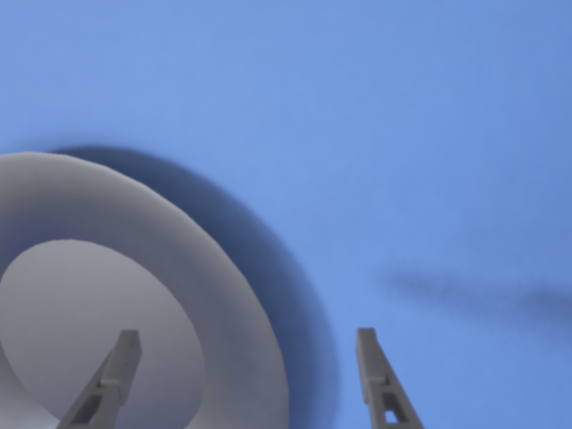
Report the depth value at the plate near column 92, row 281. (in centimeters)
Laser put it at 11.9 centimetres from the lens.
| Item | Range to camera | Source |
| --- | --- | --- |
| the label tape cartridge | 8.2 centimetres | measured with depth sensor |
11.9 centimetres.
